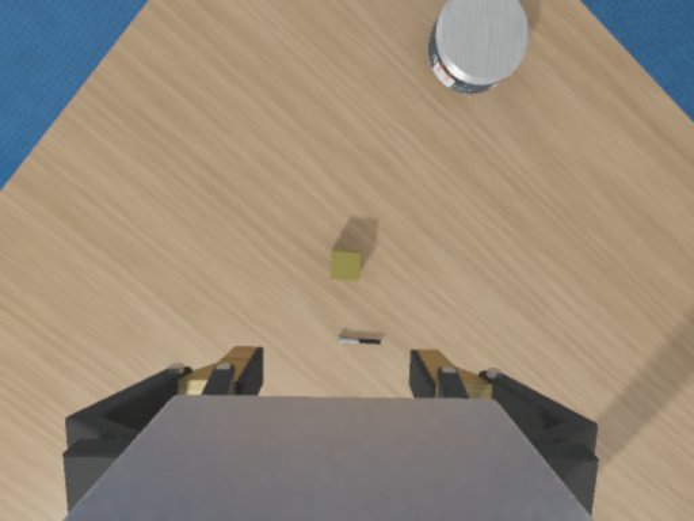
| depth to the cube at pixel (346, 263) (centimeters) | 35 |
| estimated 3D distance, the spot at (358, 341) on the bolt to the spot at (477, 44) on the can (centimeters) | 30 |
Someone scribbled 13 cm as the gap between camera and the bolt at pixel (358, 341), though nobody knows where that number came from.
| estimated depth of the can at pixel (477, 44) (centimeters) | 32.3 |
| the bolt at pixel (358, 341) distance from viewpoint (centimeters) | 38.2 |
